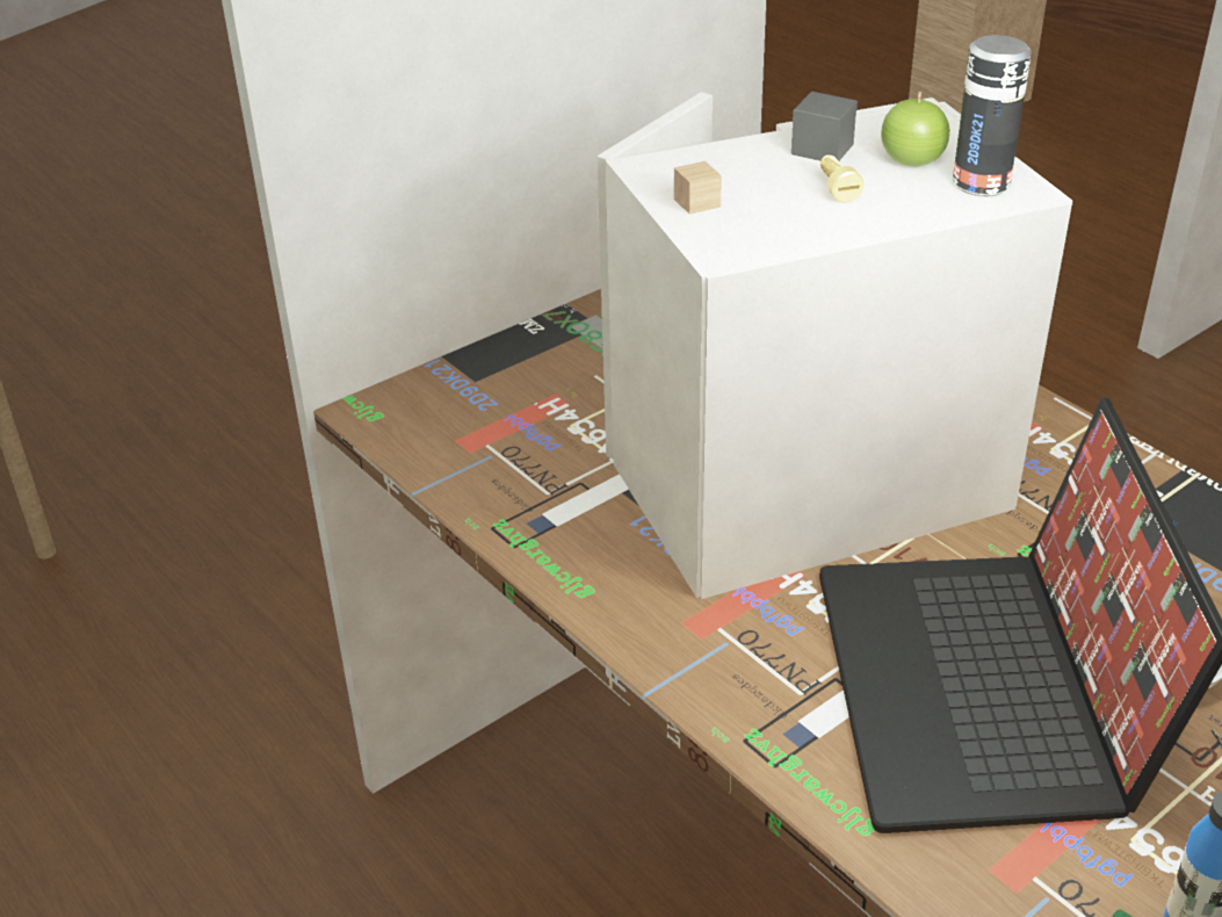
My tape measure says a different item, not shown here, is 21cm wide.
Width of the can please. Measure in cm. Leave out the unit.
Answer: 5
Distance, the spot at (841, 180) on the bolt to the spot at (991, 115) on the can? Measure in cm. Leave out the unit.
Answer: 14
